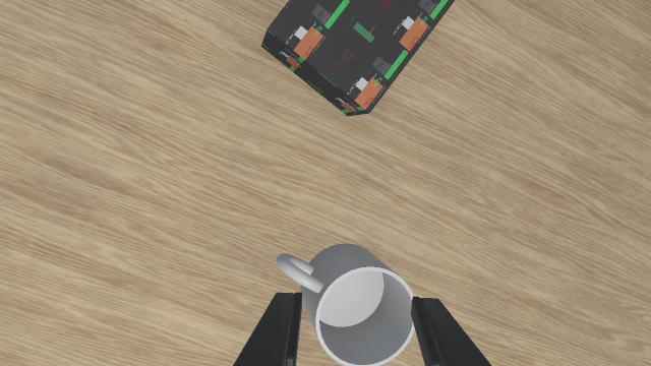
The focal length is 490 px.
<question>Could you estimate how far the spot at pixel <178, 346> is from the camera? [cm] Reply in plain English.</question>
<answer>I'd say 42.8 centimeters.</answer>
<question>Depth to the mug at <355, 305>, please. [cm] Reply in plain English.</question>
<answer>Around 45.1 centimeters.</answer>
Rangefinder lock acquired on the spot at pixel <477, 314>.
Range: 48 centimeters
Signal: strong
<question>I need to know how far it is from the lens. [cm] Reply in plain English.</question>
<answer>That's 48 centimeters.</answer>
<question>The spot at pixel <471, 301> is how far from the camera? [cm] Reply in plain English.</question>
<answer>Depth: 47.7 centimeters.</answer>
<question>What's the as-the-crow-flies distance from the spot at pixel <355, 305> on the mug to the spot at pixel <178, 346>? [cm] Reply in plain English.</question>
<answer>Straight line: 16 centimeters.</answer>
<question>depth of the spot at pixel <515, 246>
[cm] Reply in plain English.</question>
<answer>The camera is 48 centimeters from the spot at pixel <515, 246>.</answer>
